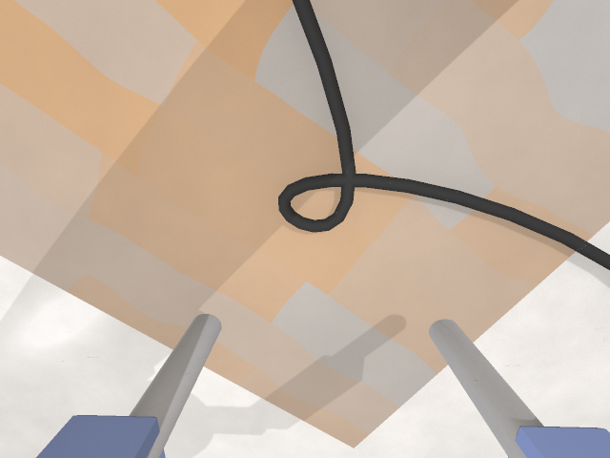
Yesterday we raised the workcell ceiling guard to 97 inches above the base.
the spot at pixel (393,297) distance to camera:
5.6 inches
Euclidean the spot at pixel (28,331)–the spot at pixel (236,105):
7.6 inches
